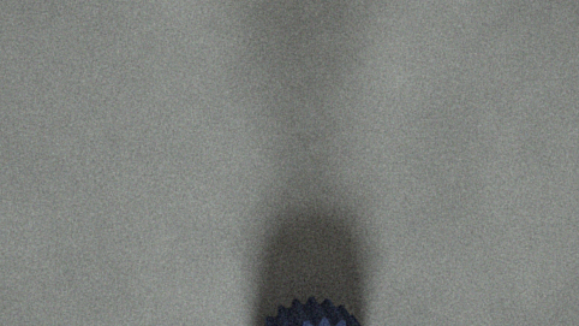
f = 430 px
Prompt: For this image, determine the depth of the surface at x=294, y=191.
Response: 127 mm

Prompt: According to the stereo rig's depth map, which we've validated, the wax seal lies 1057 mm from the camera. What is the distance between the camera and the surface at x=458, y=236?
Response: 137 mm

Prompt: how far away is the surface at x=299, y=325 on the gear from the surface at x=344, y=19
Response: 87 mm

